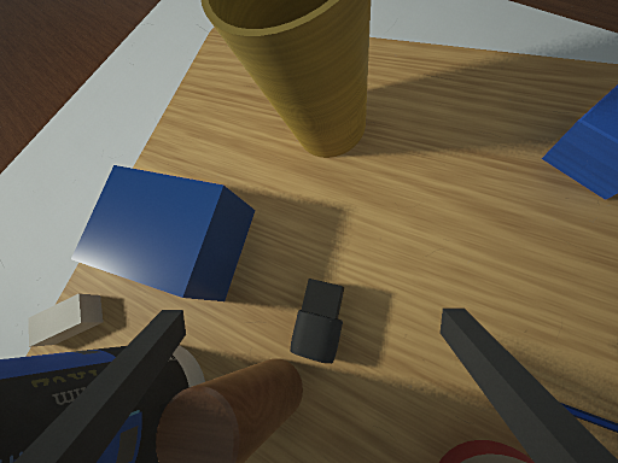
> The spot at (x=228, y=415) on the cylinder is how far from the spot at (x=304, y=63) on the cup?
125 millimetres.
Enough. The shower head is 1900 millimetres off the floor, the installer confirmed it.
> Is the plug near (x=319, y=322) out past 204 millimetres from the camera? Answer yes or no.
No.
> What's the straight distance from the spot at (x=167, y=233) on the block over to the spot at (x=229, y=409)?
101 millimetres.
